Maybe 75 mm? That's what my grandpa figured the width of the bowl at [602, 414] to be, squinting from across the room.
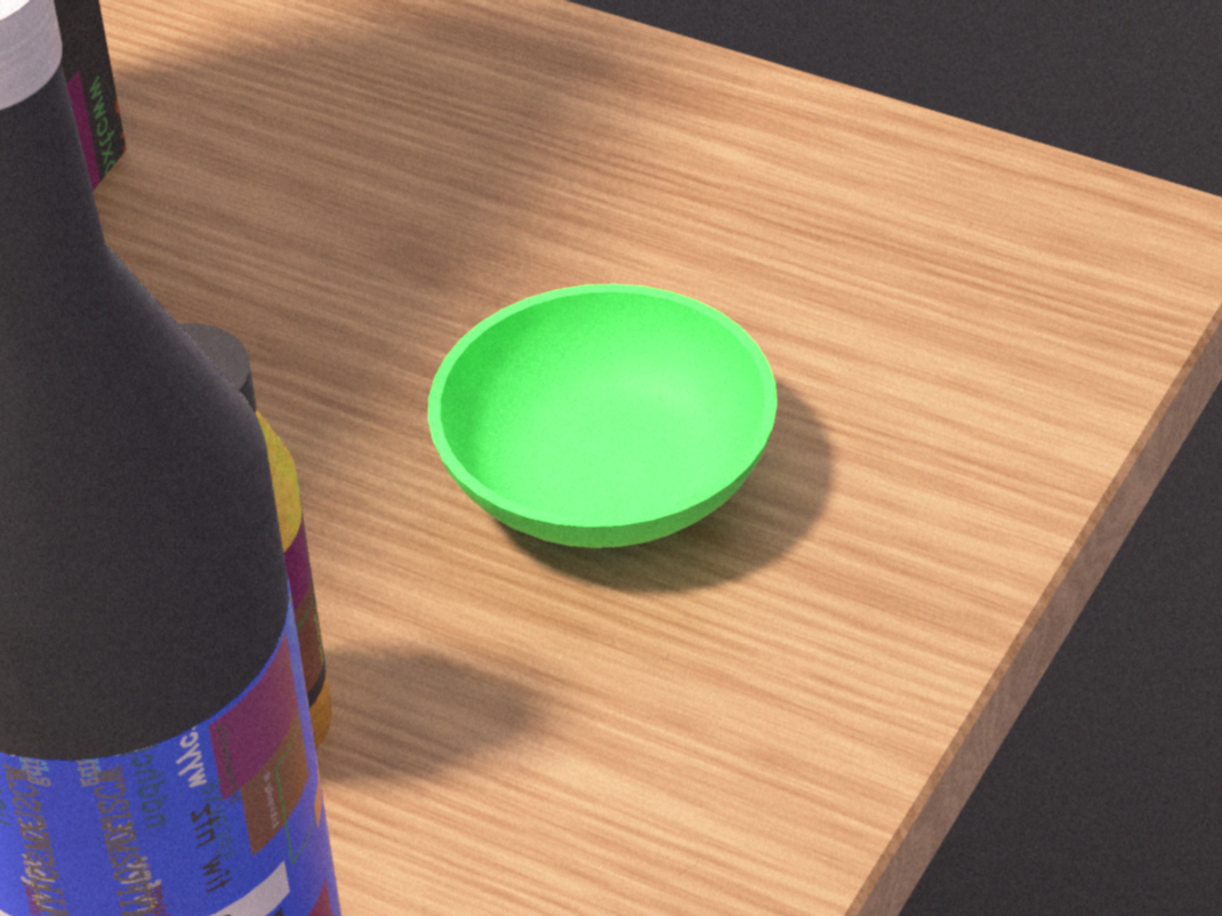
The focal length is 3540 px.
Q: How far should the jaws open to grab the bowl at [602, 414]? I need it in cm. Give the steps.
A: Depth ≈ 88.9 cm
Opposite edges: (428, 416), (773, 416)
Span in pixels = 773 − 428 = 345 px
True span = depth × span in pixels ÷ focal length = 88.9 × 345 ÷ 3540 = 8.7 cm
